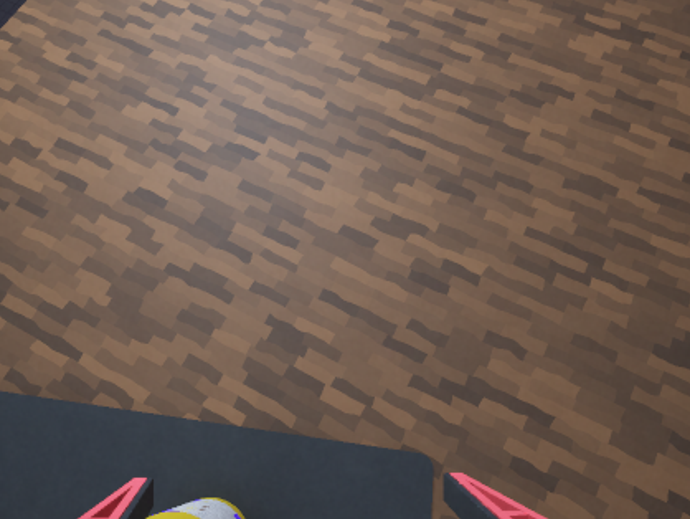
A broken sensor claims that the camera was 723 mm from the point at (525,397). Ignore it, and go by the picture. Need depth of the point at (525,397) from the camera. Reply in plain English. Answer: Along the camera's viewing axis, the point at (525,397) is 336 mm out.
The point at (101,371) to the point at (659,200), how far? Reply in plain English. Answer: As the crow flies, the point at (101,371) to the point at (659,200) is 438 mm.
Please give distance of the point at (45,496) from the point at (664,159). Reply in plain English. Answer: Measured point to point, the point at (45,496) and the point at (664,159) are 521 mm apart.
